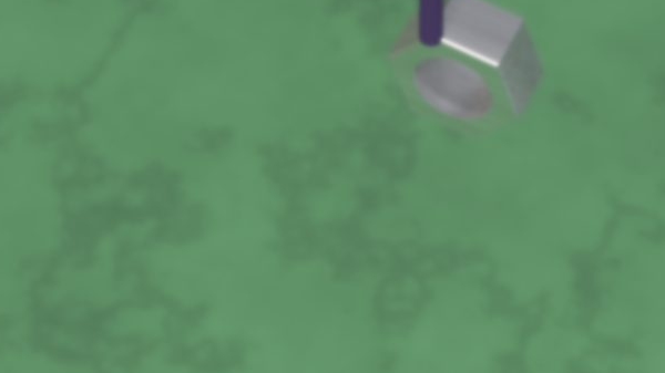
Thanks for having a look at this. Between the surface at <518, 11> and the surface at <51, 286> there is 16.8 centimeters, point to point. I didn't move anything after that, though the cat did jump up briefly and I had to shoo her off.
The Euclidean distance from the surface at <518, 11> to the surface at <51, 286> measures 16.8 centimeters.
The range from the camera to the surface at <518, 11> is 90.1 centimeters.
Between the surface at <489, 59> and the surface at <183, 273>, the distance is 40.4 centimeters.
